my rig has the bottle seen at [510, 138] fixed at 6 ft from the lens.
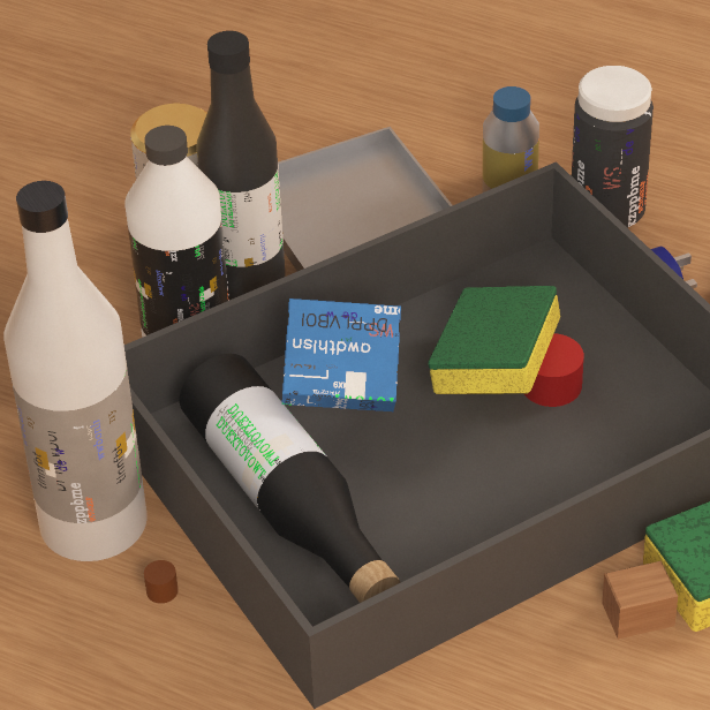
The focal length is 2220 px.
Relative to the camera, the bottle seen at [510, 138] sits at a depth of 6 ft.
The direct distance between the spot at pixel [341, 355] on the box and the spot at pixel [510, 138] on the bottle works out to 1 ft.
